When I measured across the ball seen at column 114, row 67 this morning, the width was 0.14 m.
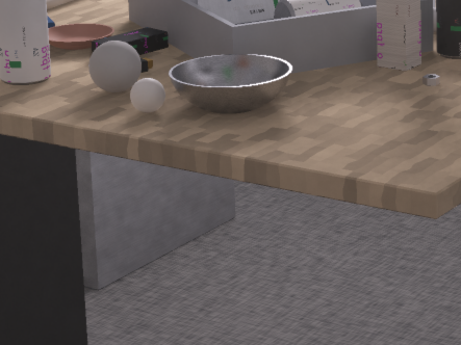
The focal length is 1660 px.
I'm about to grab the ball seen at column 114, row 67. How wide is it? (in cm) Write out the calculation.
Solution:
True size = 14.0 cm (given)
No estimate is needed, so the answer is 14.0 cm.
